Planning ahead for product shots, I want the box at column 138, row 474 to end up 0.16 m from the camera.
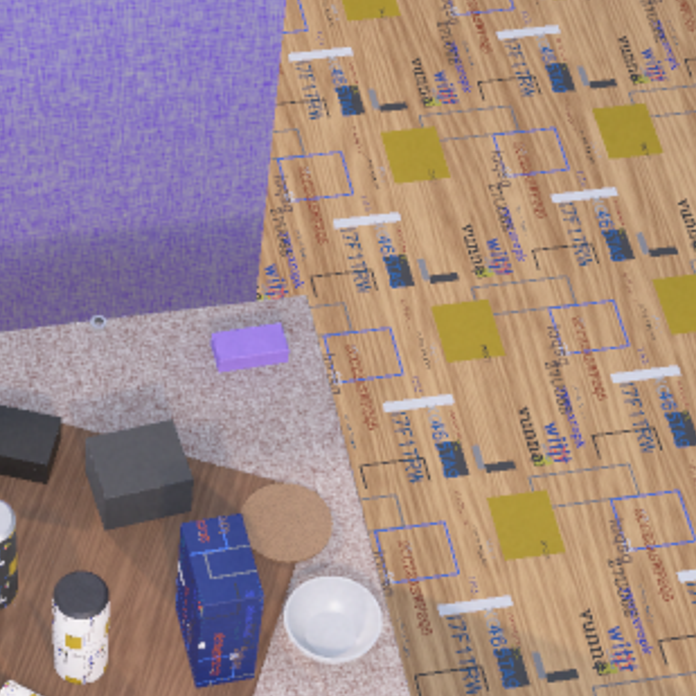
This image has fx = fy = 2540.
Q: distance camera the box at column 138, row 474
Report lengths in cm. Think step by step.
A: Physical size ≈ 9.8 cm
Opposite edges: (91, 485), (186, 464)
Apparent size = √((186 - 91)² + (485 - 464)²) = 97 px
Distance from the camera = focal length × physical size / apparent size = 2540 × 9.8 / 97 = 256.6 cm
